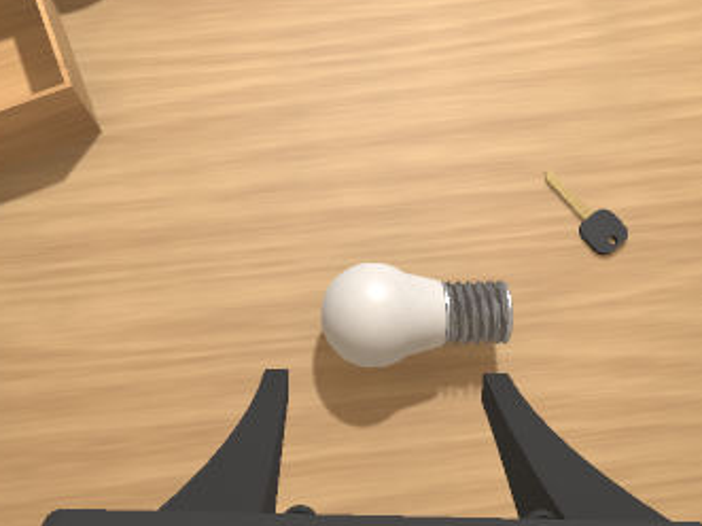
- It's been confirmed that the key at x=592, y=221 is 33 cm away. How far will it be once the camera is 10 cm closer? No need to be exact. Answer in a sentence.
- It works out to 23 cm.
